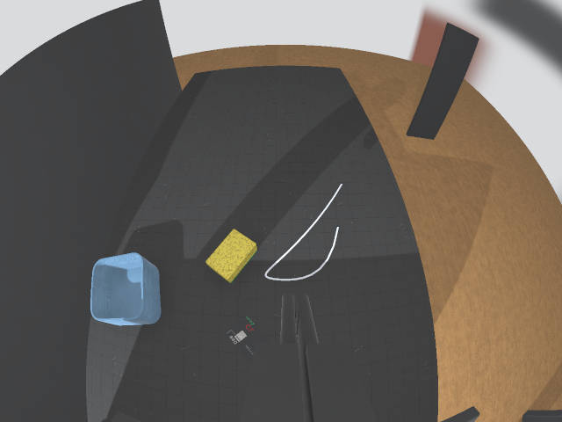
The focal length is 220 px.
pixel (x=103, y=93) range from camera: 19.1 inches
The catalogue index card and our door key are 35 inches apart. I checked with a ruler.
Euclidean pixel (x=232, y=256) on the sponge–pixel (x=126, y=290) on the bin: 10.7 inches
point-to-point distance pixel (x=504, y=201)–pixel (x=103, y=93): 118.6 inches
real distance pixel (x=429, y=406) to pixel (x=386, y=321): 9.2 inches
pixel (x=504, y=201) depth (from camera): 57 inches
